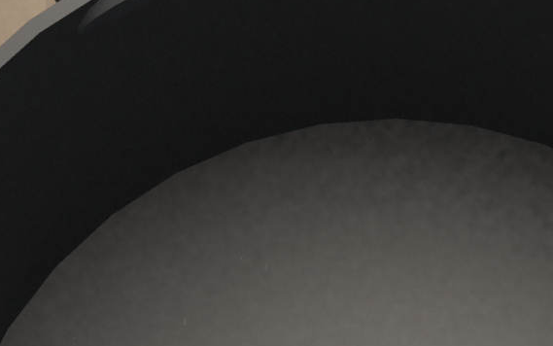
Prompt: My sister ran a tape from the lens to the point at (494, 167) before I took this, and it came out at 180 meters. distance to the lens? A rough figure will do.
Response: Roughly 0.59 meters. The 180 meters figure must have the wrong number or unit.

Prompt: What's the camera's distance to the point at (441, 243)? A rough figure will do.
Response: About 0.59 meters.

